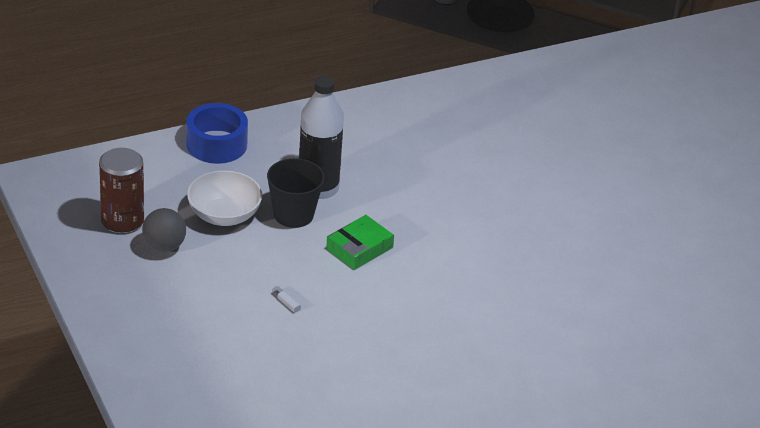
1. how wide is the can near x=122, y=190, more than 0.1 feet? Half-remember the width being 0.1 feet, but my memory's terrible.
Yes
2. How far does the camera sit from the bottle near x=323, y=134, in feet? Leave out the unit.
9.7
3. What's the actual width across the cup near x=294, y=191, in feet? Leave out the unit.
0.3
